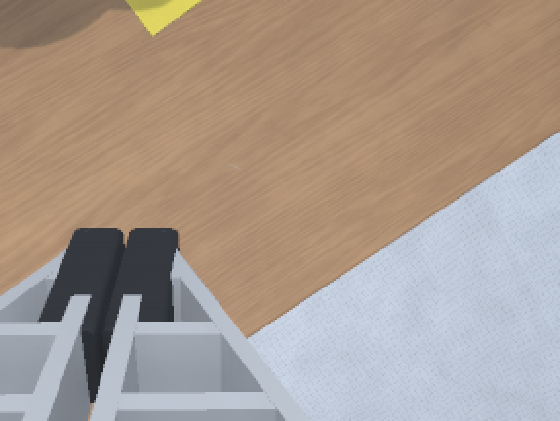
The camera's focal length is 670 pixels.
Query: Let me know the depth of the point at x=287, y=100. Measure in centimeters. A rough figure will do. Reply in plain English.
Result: Estimated at 39 cm.
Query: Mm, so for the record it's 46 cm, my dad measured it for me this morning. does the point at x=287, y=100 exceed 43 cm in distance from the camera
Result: yes
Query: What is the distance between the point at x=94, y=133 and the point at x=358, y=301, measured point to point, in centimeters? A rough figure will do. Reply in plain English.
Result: Straight line: 114 cm.
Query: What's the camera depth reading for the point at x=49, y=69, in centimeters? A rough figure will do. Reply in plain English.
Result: That's 43 cm.
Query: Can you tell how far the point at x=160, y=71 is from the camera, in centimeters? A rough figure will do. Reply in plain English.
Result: The camera is 44 cm from the point at x=160, y=71.
